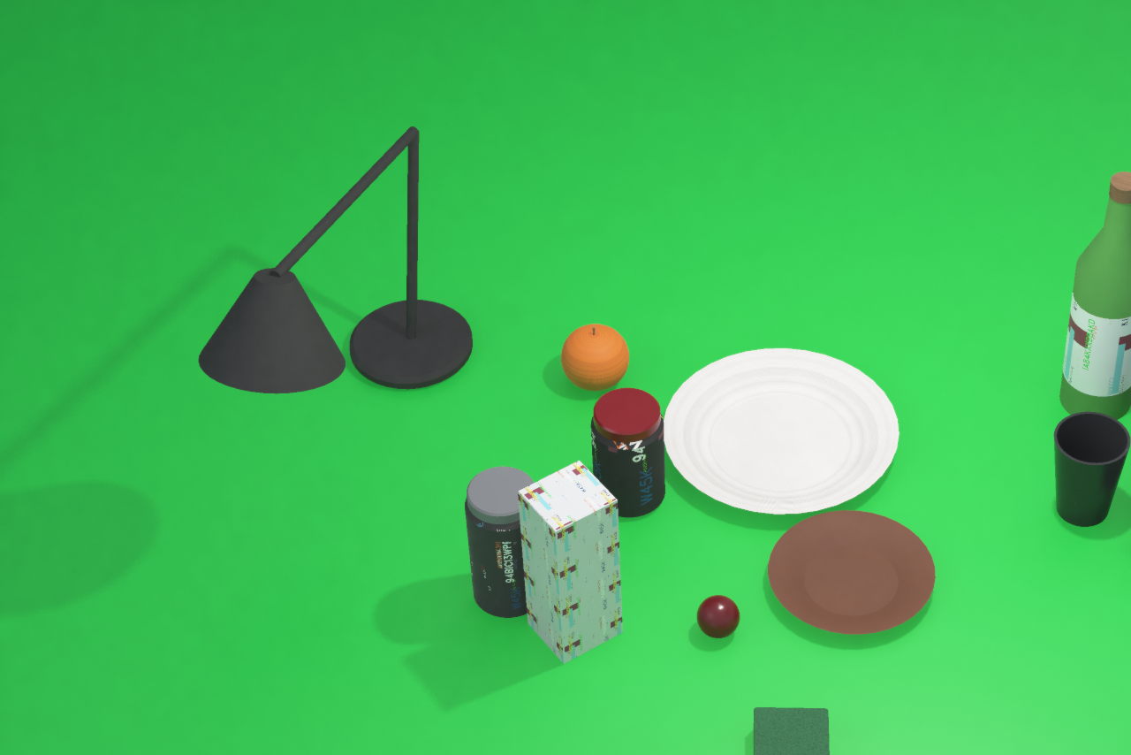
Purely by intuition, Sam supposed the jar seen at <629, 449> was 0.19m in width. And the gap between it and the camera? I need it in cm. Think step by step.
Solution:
Actual size: about 7.3 cm
Edges: (592, 453), (664, 451)
Size in the image = sqrt((664 - 592)^2 + (453 - 451)^2) = 72 px
Focal length: about 2560 px
Depth = focal length * actual size / size in the image = 2560 * 7.3 / 72 = 259.6 cm
